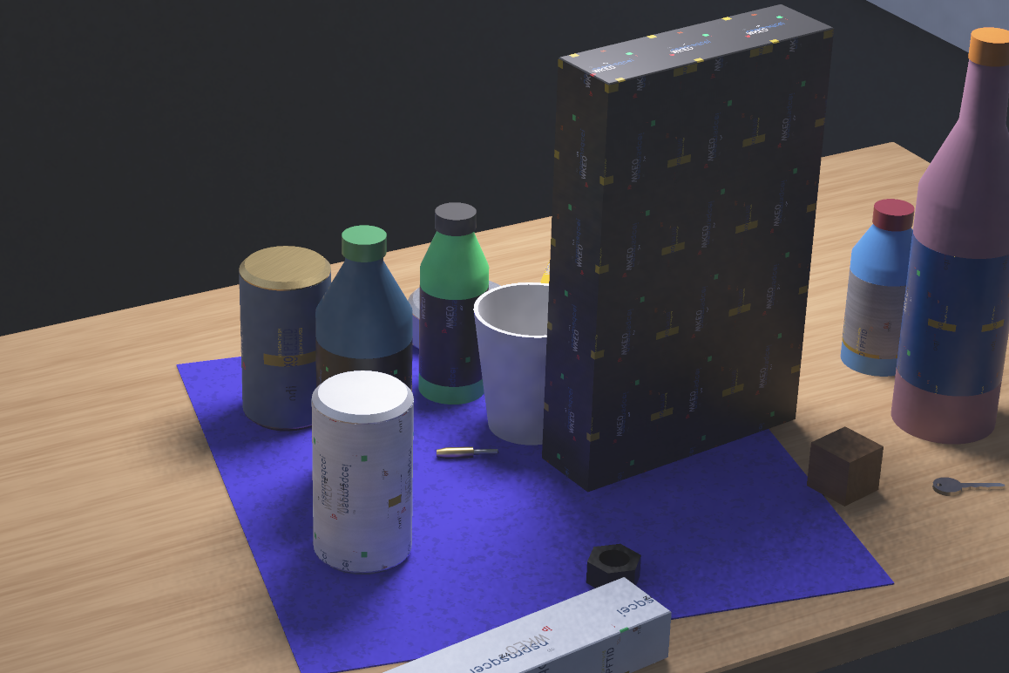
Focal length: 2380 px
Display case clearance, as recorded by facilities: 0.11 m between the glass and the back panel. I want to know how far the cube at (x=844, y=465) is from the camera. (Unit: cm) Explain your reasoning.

True span ≈ 5.0 cm
Opposite edges: (808, 462), (880, 470)
Span in pixels = √((880 - 808)² + (470 - 462)²) = 72 px
Distance from the camera = focal length × true span / span in pixels = 2380 × 5.0 / 72 = 165.3 cm
